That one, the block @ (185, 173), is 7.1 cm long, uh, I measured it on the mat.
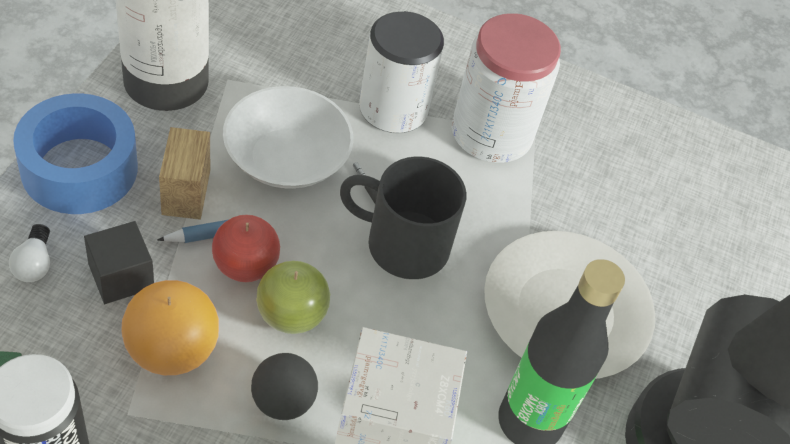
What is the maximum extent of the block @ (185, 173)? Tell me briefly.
7.1 cm.
